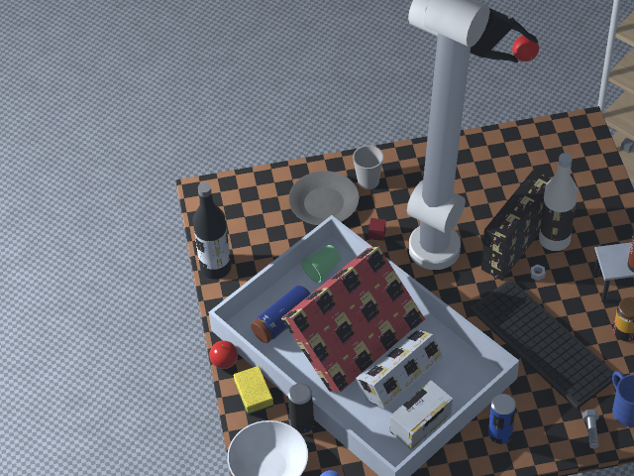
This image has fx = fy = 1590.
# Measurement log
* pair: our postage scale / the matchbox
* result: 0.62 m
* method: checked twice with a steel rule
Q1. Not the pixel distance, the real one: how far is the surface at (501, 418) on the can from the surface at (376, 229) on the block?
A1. 0.64 m.

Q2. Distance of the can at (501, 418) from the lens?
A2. 3.43 m.

